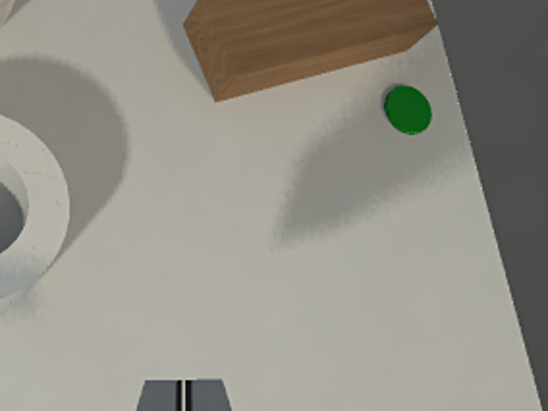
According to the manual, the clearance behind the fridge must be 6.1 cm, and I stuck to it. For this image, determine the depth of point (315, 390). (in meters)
0.241 metres

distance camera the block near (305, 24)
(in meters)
0.255 metres

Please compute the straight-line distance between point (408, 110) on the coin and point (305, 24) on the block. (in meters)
0.054 metres

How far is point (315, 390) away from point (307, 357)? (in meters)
0.01 metres

